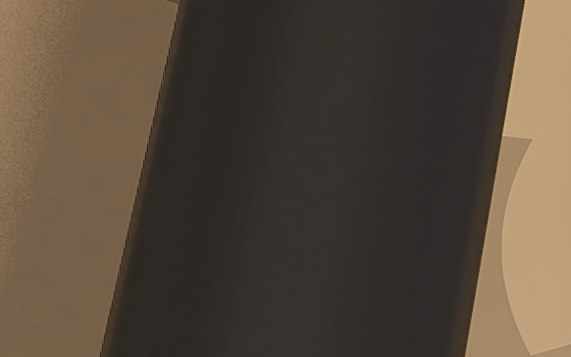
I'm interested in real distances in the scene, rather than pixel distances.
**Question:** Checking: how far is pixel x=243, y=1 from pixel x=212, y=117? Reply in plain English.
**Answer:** About 1.6cm apart.

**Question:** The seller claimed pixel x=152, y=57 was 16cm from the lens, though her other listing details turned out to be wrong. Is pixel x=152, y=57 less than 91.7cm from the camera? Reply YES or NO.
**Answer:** YES

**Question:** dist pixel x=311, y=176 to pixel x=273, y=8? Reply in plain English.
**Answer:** I'd say 2.3cm.

